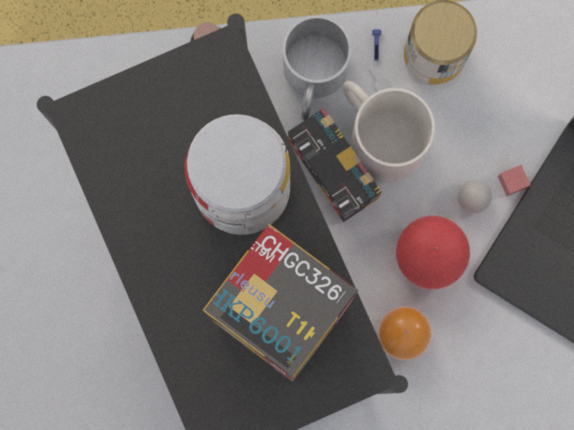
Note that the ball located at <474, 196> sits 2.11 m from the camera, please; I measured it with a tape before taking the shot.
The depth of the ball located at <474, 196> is 2.11 m.
